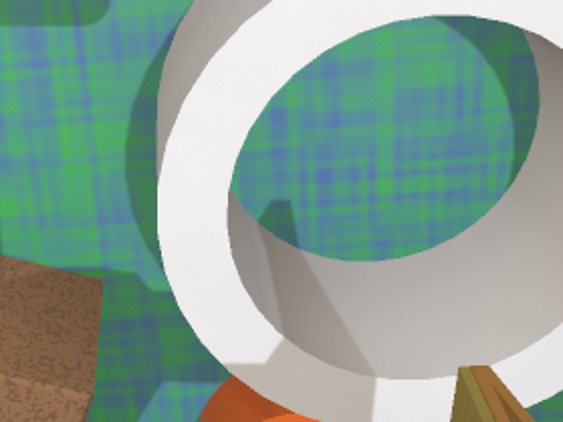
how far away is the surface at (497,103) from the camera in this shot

238 mm.

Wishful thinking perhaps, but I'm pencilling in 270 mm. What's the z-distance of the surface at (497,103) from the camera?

238 mm.

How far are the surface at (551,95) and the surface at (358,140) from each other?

44 mm.

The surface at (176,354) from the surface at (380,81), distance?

87 mm.

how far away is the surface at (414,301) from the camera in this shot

235 mm.

